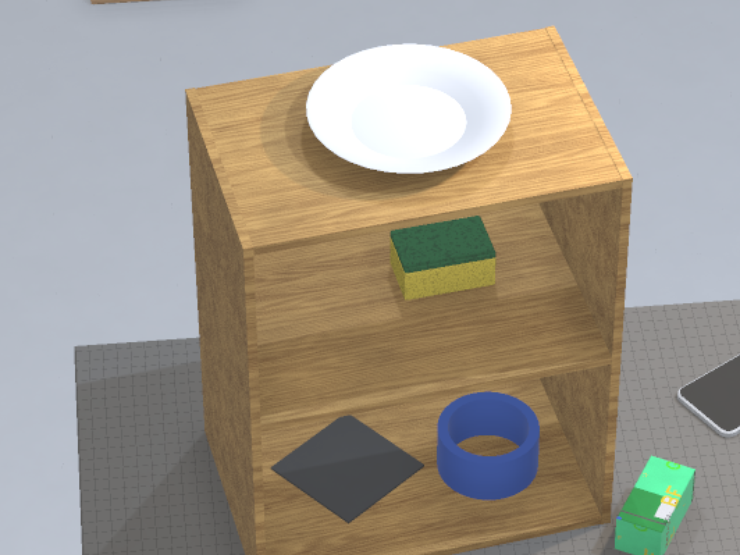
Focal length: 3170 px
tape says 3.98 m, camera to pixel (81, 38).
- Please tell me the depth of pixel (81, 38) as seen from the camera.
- 3.98 m, as you mentioned.
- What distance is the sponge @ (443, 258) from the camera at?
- 2.28 m.
